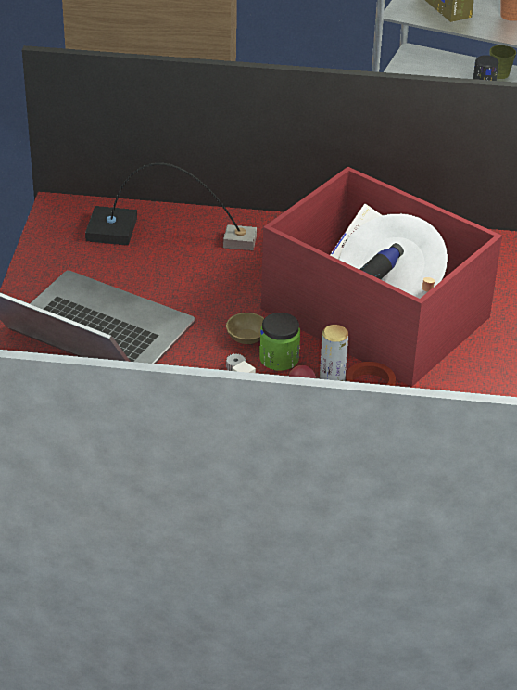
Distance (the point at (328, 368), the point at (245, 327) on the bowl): 0.26 metres.
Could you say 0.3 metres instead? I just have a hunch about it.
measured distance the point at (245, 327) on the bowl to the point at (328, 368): 0.26 metres.
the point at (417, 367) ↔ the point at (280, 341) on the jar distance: 0.29 metres.
